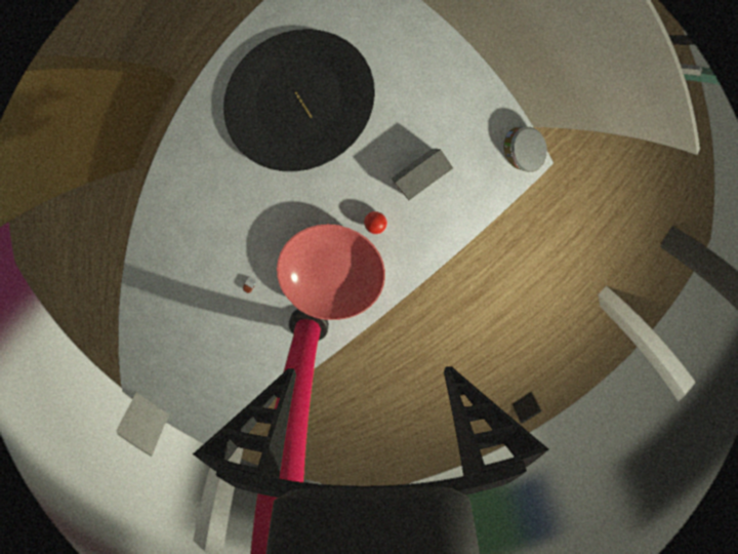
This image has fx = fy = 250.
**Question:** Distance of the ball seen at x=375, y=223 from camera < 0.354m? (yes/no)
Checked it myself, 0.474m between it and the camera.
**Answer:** No.

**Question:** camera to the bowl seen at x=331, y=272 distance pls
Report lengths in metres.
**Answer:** 0.573m.

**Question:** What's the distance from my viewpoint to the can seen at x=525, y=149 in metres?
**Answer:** 0.399m.

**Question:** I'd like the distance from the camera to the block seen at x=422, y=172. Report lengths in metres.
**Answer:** 0.417m.

